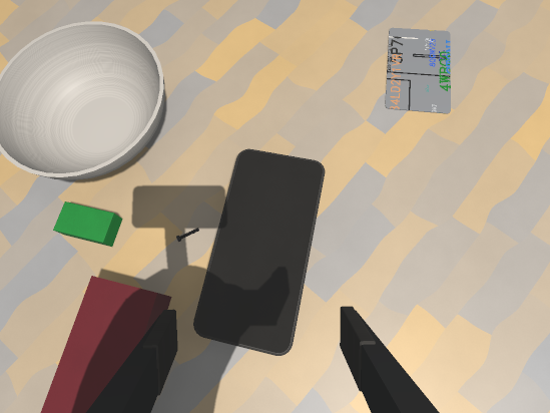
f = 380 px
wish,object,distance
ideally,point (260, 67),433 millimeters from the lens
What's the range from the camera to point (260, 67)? 353 millimeters
